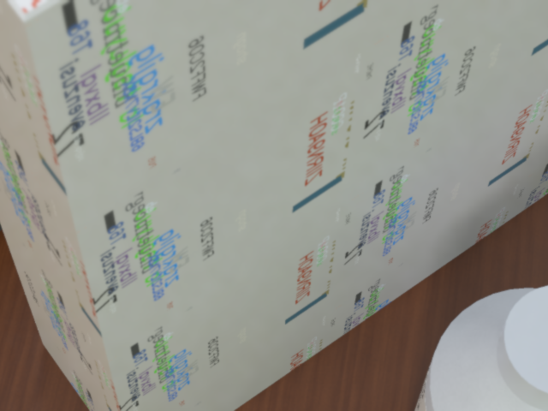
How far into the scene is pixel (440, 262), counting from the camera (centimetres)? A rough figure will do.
52 centimeters
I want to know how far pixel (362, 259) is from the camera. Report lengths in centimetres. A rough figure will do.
45 centimeters
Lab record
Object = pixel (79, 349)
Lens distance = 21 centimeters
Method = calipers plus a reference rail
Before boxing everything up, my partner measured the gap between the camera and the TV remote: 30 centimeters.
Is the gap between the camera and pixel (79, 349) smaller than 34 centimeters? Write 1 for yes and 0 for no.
1
